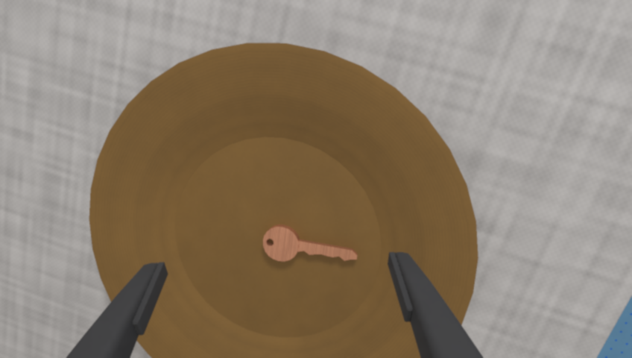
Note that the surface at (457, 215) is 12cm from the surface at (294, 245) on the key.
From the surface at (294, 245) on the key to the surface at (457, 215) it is 12cm.
